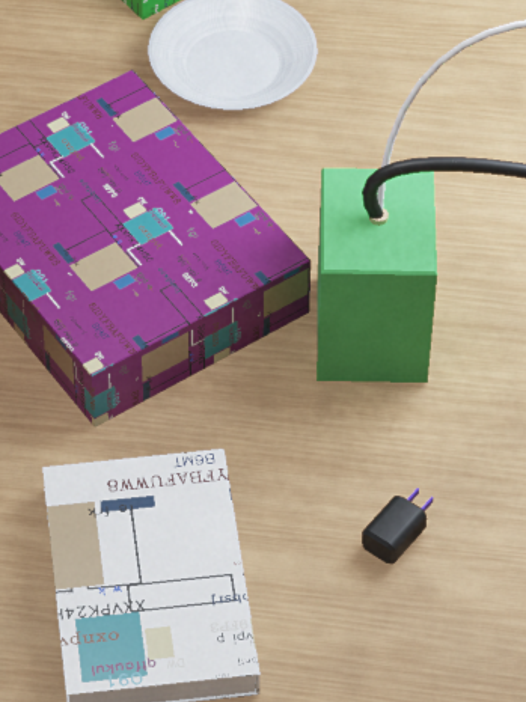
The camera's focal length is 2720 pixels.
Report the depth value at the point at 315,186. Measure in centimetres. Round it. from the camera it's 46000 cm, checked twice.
Roughly 220 cm. The 46000 cm figure must have the wrong number or unit.

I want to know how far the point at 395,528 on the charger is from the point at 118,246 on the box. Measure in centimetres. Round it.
31 cm

